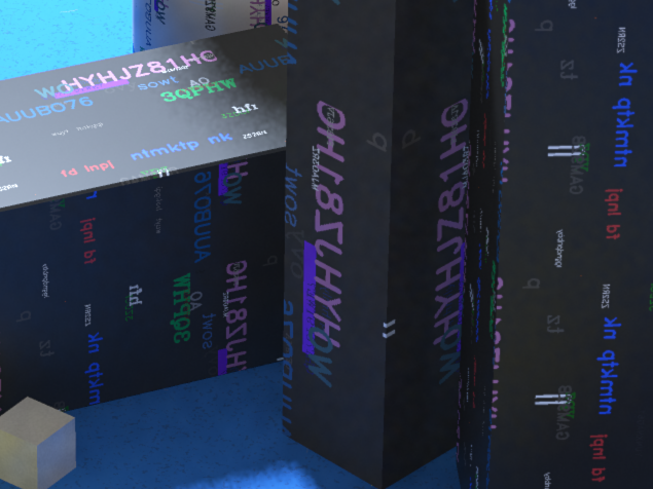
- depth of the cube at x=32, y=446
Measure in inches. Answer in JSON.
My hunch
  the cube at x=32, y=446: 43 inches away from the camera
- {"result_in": 48.4}
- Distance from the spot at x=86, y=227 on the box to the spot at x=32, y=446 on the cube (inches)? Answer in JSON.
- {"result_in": 2.5}
